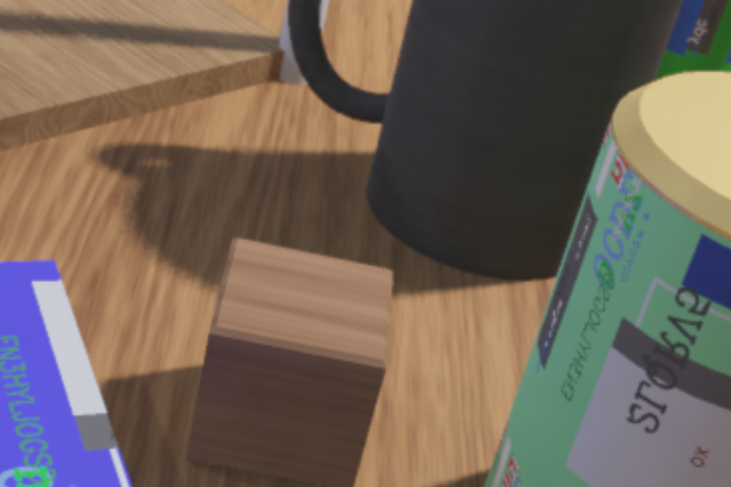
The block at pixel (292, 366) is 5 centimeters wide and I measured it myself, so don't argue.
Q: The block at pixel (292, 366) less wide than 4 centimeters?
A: no
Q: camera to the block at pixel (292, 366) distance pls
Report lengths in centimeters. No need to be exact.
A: 39 centimeters
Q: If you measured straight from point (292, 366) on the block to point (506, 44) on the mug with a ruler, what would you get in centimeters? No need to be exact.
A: 16 centimeters
